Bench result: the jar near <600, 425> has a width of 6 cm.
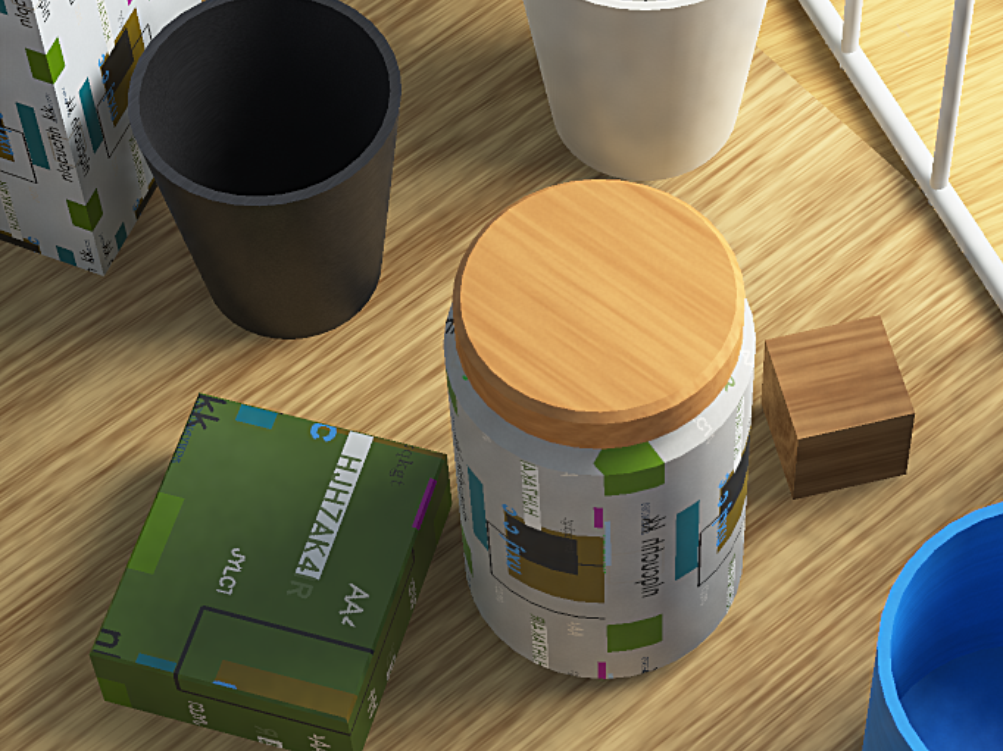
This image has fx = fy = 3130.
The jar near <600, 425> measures 6 cm across.
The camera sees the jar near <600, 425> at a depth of 59 cm.
